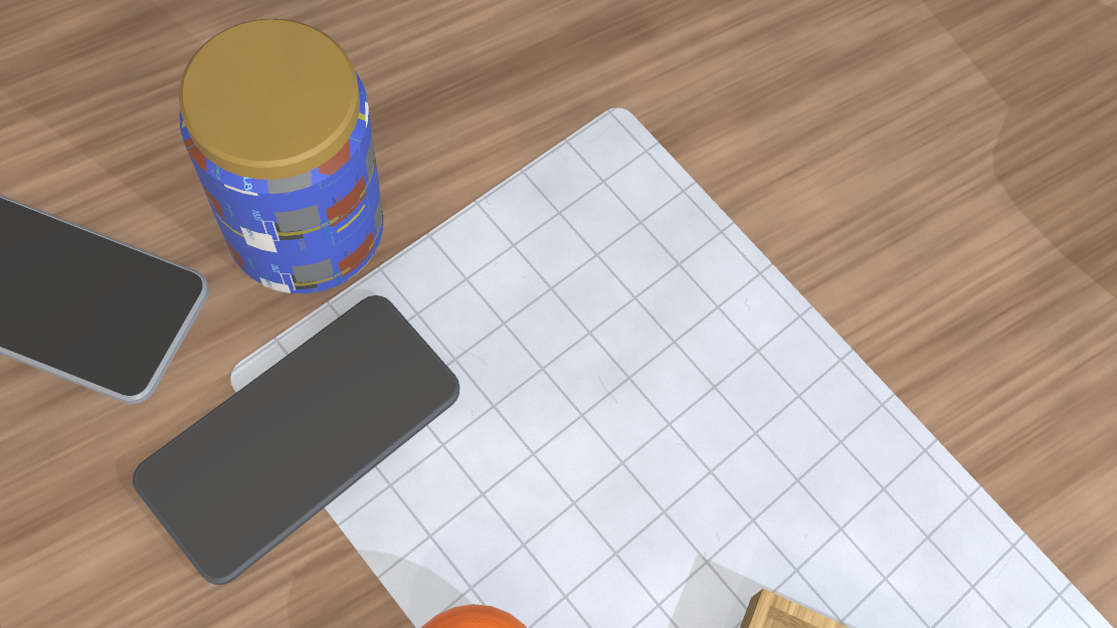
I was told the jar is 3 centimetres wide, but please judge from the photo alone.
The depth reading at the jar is 52 centimetres.
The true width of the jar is 8 centimetres.
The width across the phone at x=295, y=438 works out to 7 centimetres.
